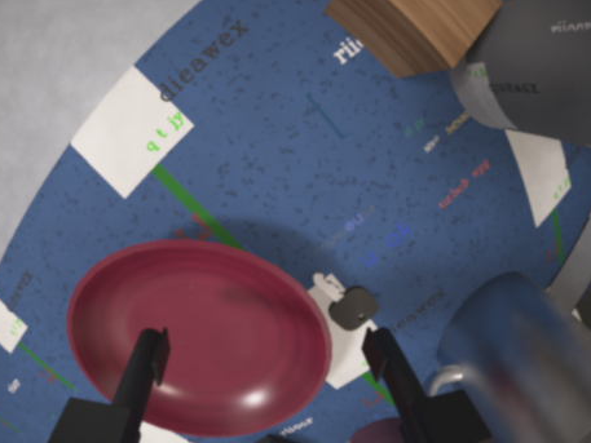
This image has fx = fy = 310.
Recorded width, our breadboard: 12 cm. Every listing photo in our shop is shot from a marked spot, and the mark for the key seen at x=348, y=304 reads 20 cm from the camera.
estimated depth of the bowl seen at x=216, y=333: 19.3 cm.
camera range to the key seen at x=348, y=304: 20 cm.
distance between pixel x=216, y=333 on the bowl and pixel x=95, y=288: 8.6 cm.
